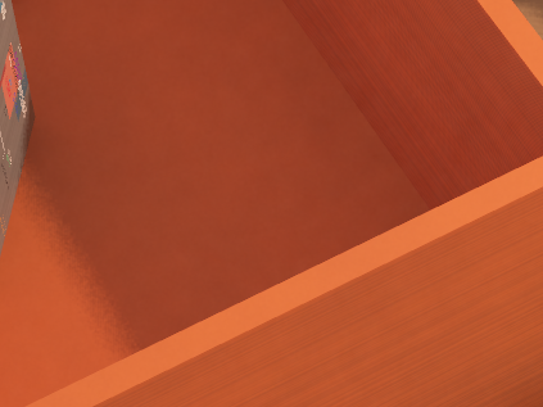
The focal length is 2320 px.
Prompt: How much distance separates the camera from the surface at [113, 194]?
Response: 38.6 inches.

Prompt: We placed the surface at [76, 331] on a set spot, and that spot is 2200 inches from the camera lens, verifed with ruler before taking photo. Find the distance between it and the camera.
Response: It looks closer to 37.2 inches, so I'd double-check that 2200 inches.

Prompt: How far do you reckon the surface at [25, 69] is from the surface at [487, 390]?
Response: 9.6 inches.

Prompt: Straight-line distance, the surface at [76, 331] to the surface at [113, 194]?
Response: 2.7 inches.

